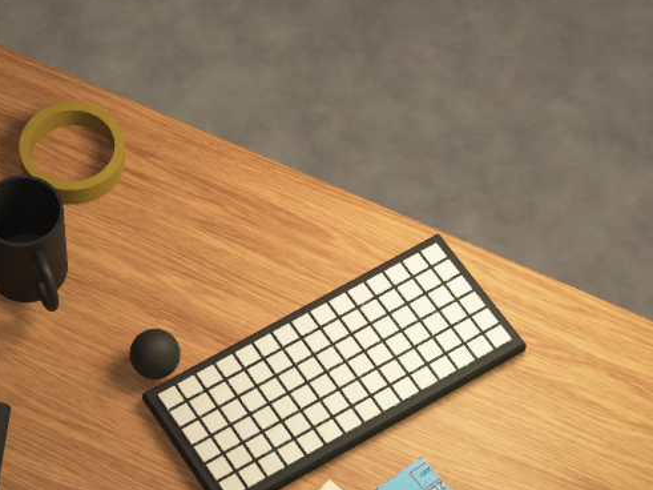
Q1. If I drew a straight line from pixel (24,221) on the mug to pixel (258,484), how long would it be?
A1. 0.32 metres.

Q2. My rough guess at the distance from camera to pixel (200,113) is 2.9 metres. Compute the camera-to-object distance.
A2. 2.93 metres.

